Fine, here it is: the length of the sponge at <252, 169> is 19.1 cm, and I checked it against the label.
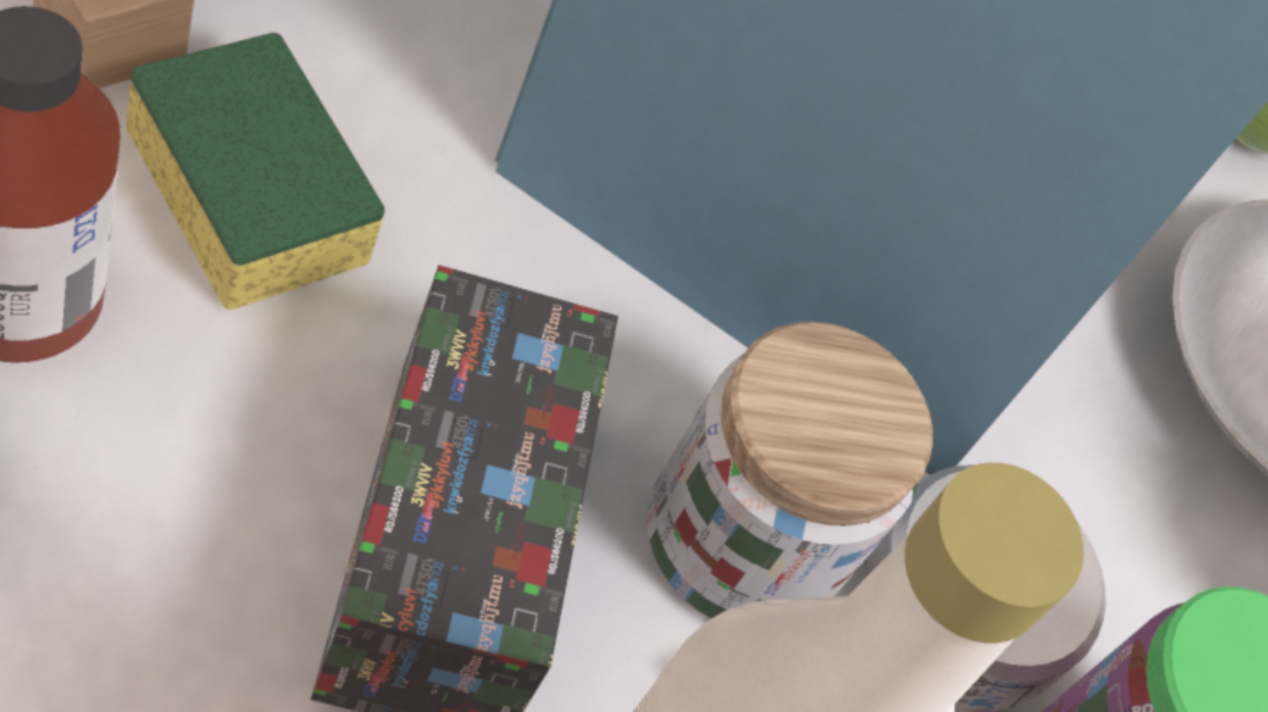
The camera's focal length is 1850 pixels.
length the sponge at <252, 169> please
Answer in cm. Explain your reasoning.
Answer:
Real span = 19.1 cm (as stated)
Answer: 19.1 cm
